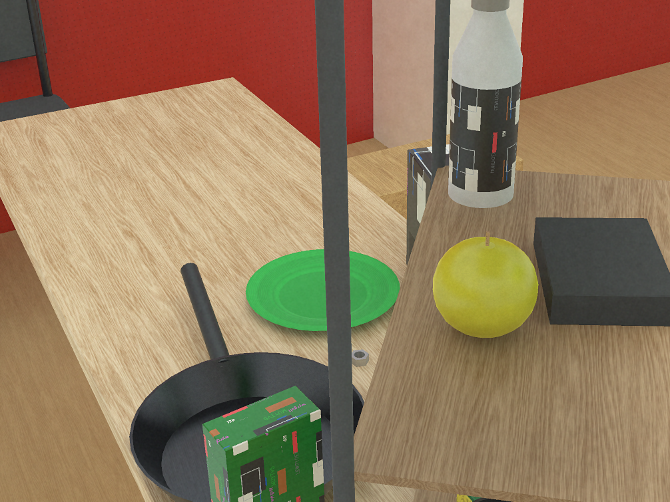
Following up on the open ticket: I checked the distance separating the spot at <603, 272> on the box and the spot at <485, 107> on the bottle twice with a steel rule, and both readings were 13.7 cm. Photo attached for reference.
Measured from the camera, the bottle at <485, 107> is 62.4 cm away.
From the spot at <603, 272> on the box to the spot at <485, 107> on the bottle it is 13.7 cm.
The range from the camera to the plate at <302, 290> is 100.8 cm.
